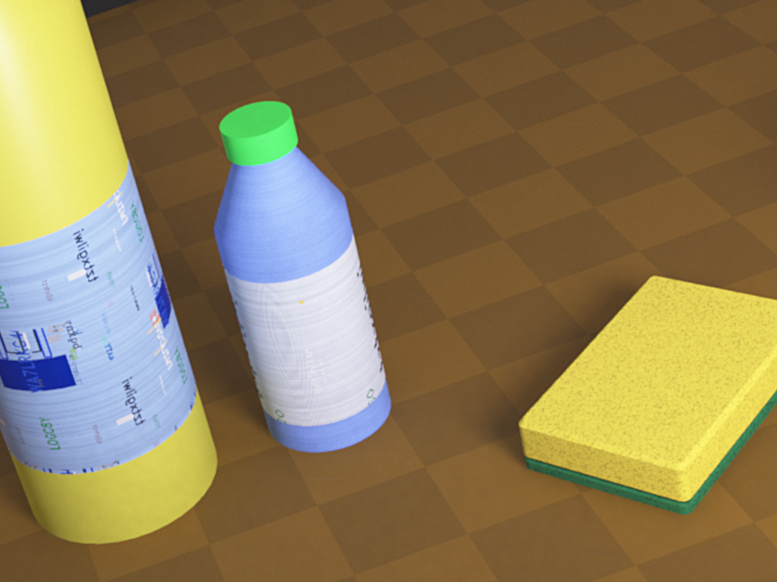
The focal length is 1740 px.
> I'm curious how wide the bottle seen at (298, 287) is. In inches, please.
2.2 inches
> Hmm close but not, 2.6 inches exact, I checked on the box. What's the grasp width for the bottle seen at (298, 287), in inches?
That's given as 2.6 inches.
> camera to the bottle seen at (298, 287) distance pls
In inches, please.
The depth is 33.8 inches.
